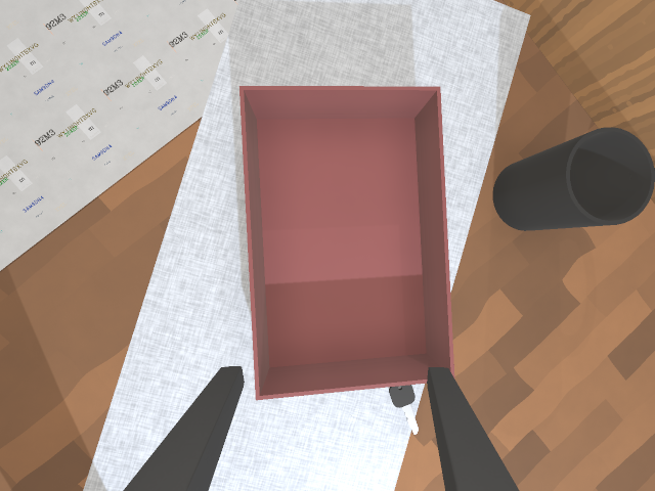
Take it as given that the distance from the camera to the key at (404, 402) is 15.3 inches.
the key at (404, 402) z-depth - 15.3 inches
